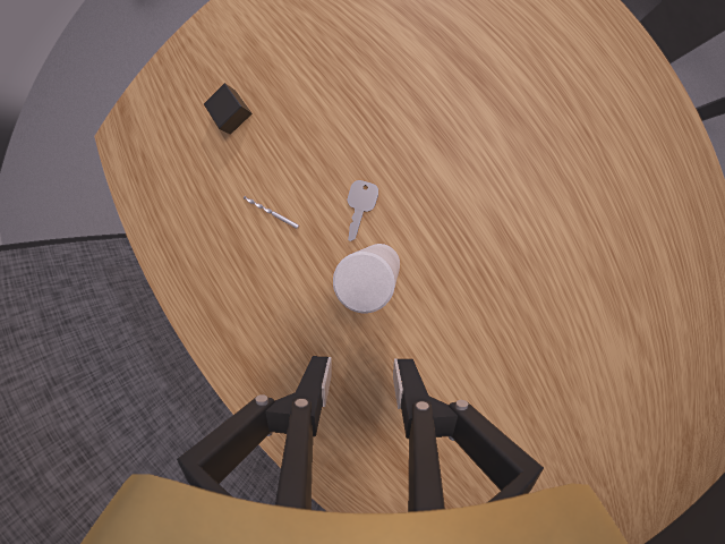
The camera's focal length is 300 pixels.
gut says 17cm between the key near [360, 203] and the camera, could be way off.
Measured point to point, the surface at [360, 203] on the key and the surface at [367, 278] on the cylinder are 9.4cm apart.
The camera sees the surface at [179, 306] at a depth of 27.2cm.
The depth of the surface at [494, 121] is 20cm.
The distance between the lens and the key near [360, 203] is 22.4cm.
